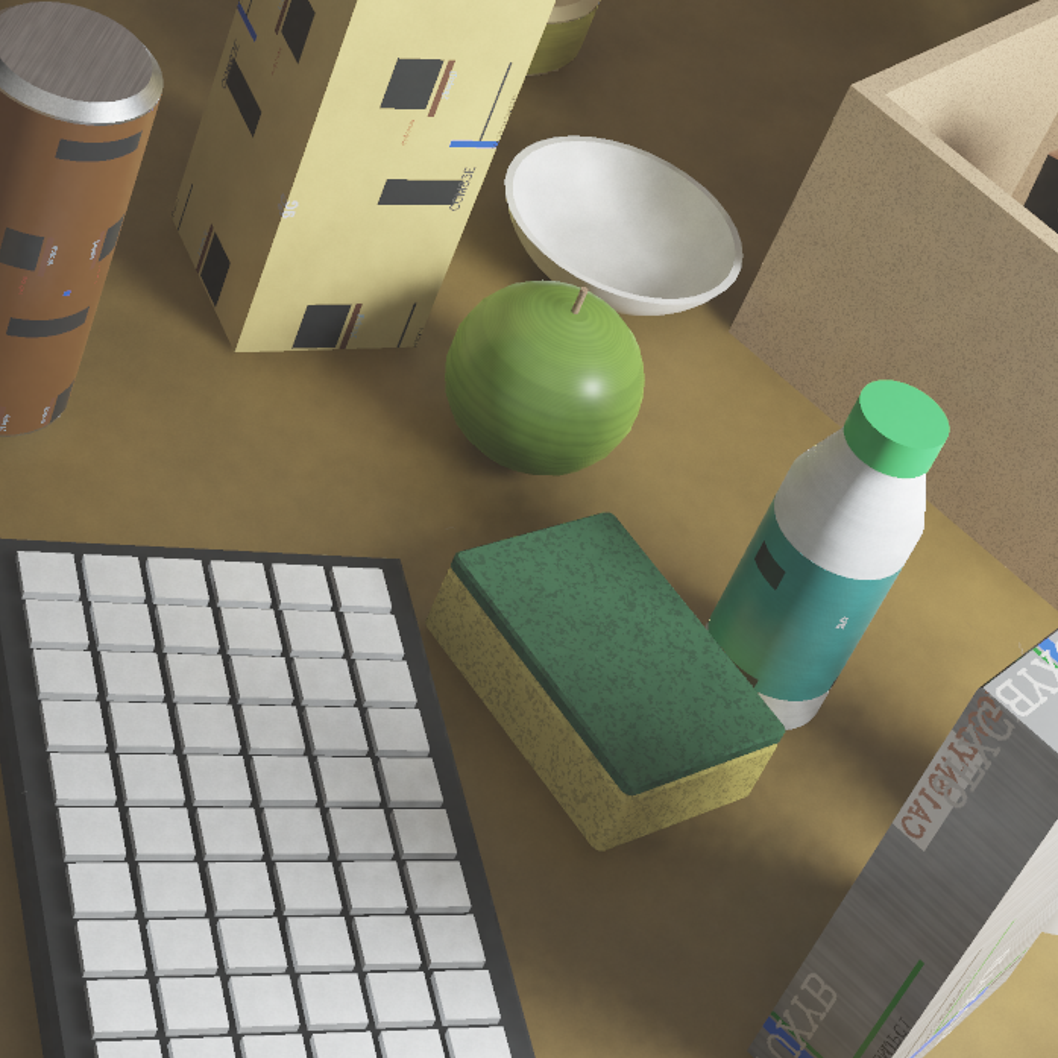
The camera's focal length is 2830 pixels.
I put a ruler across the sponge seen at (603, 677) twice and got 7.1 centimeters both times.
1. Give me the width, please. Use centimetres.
7.1 centimeters
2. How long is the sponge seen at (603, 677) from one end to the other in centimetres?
10.7 centimeters
